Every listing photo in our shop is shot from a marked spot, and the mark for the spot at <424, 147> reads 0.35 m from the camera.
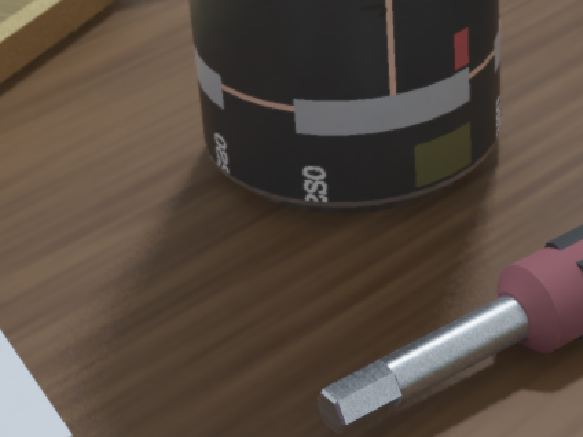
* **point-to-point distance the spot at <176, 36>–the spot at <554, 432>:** 0.167 m
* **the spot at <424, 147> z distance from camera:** 0.35 m
